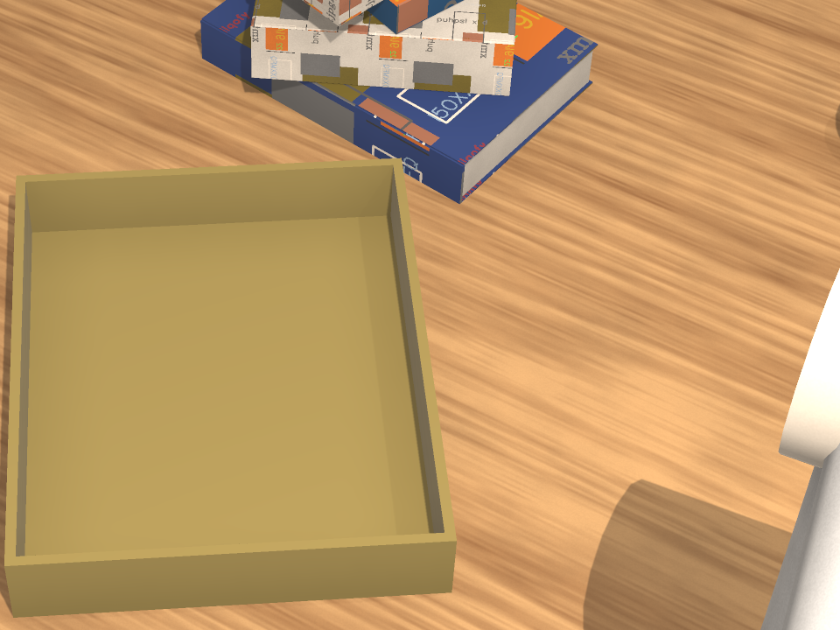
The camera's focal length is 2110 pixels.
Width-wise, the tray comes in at 8 inches.
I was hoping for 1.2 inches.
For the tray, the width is 8 inches.
